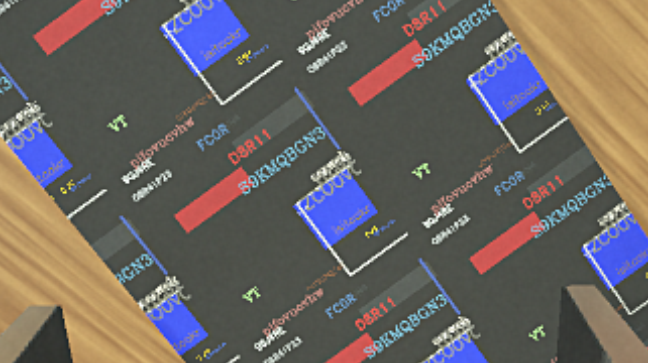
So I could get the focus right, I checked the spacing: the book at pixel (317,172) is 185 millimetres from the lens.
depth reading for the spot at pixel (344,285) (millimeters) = 188
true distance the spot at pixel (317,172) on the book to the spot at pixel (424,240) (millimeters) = 33
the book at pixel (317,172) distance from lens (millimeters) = 185
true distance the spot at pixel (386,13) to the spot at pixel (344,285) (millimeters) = 70
